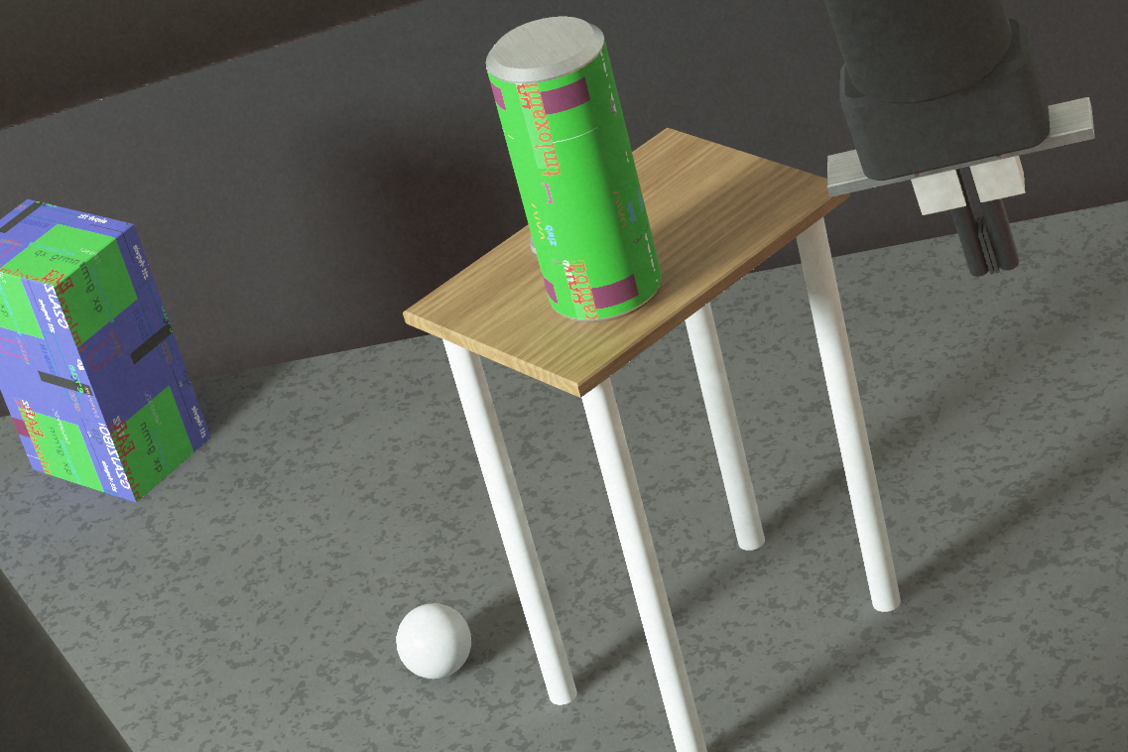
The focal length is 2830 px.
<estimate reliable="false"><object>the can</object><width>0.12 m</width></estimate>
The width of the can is 0.05 m.
